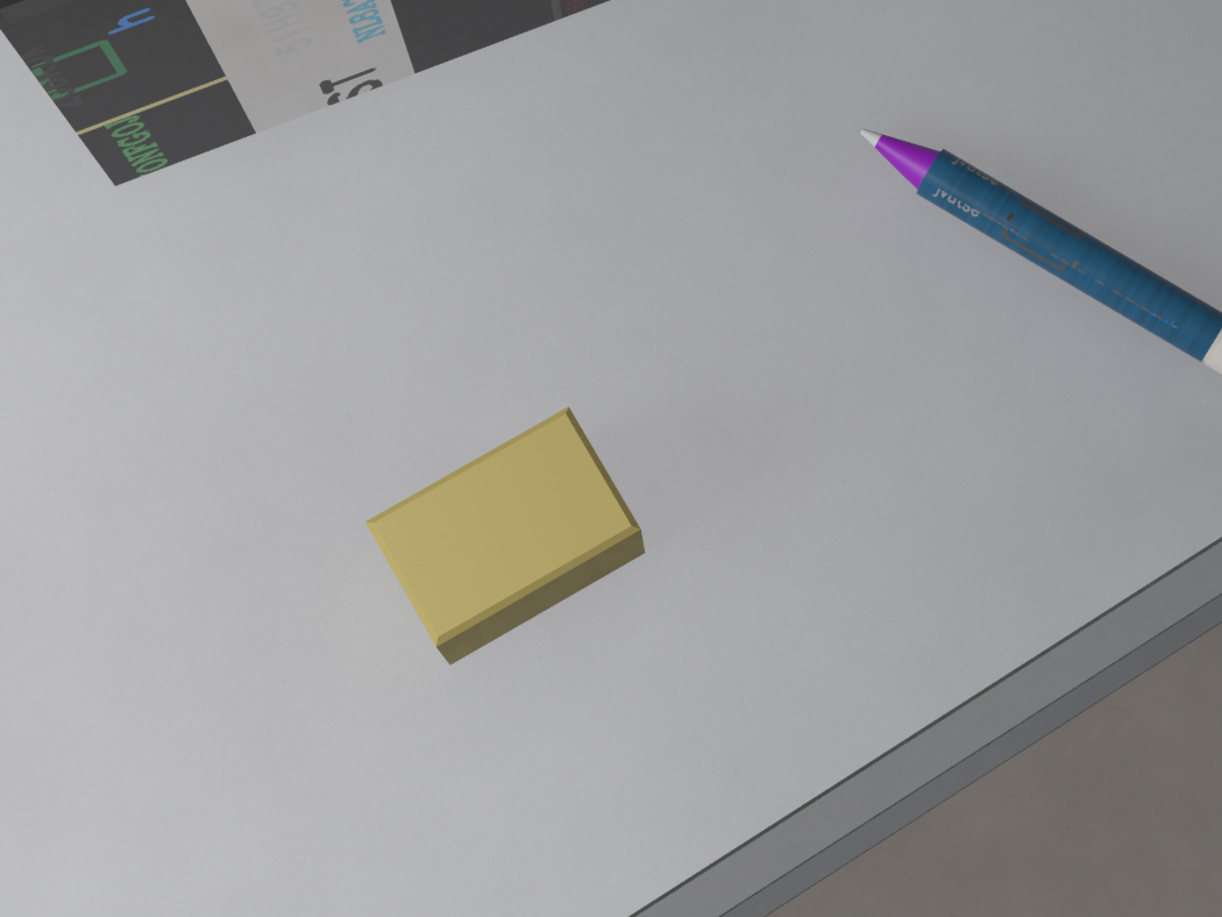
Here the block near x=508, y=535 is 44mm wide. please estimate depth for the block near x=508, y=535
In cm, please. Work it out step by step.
Actual size ≈ 4.4 cm (from the question)
Opposite edges: (407, 593), (610, 477)
Apparent size = √((610 - 407)² + (593 - 477)²) = 234 px
Focal length ≈ 2750 px
Distance from the camera = focal length × actual size / apparent size = 2750 × 4.4 / 234 = 51.7 cm
